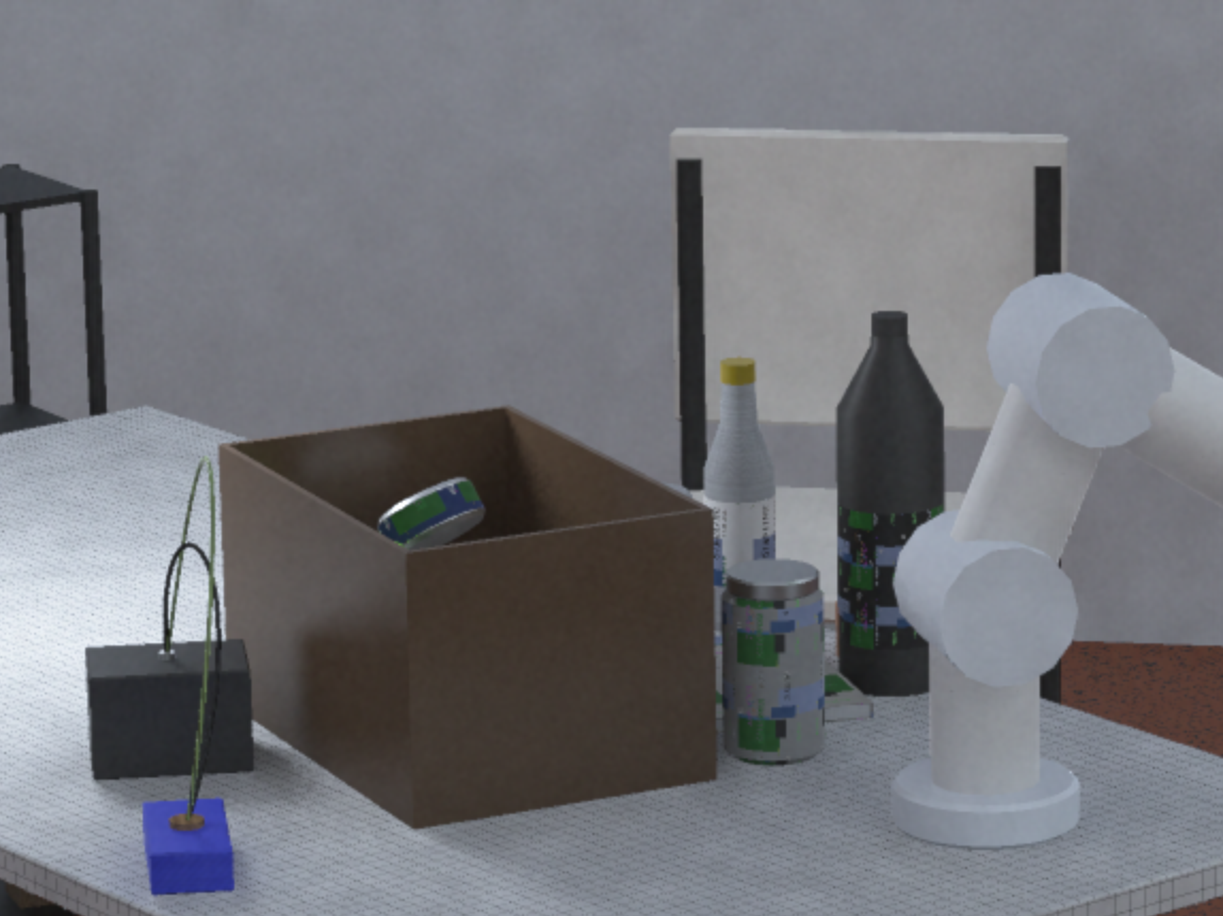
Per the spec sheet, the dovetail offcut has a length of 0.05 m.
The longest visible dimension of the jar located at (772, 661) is 0.16 m.
